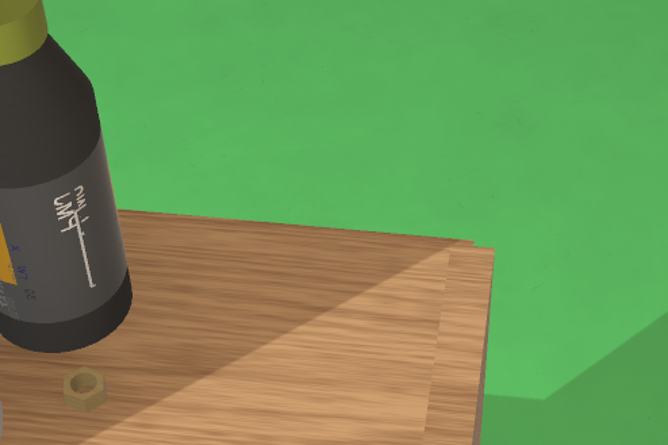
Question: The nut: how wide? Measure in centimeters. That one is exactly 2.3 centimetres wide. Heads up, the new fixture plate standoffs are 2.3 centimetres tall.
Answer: Edge to edge, the nut spans 2.3 centimetres.

